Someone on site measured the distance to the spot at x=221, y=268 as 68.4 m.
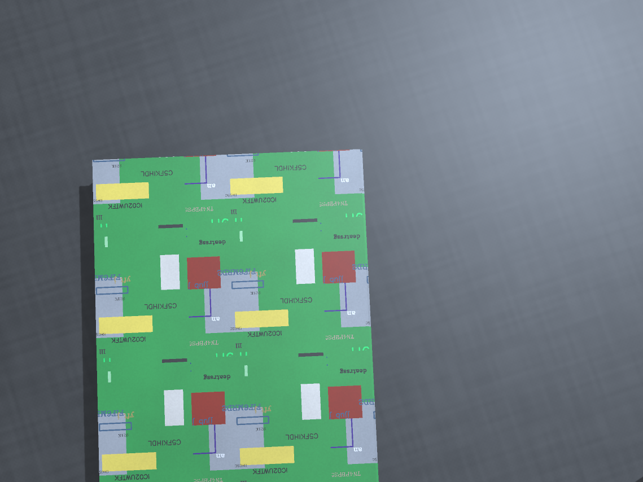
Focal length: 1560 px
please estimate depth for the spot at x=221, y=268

About 68.4 cm, going by the photo. Is 68.4 m a typo?

